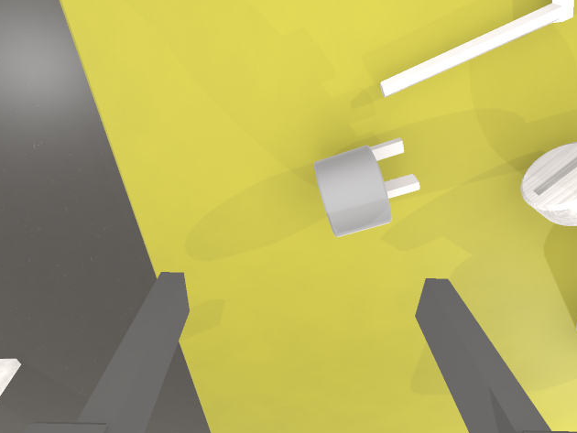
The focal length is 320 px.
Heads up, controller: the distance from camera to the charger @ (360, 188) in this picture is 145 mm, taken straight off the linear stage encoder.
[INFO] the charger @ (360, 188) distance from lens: 145 mm
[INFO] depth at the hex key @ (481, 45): 140 mm
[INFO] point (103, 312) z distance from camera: 1497 mm
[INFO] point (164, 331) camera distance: 127 mm
